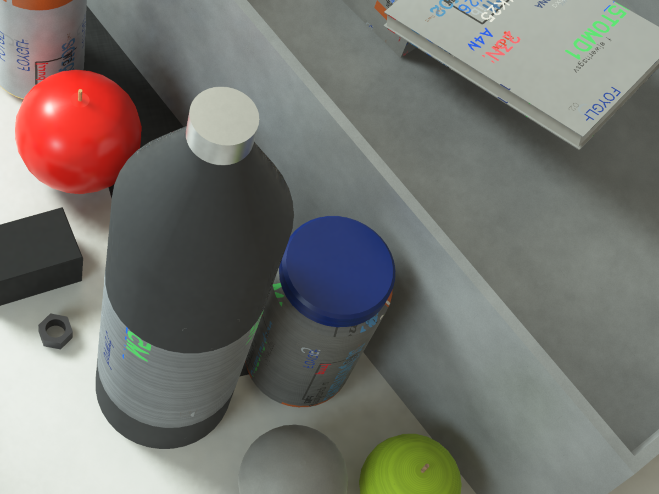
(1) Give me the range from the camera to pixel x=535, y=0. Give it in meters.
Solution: 0.902 meters
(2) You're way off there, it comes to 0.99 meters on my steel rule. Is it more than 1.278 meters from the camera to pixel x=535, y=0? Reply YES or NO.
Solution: NO
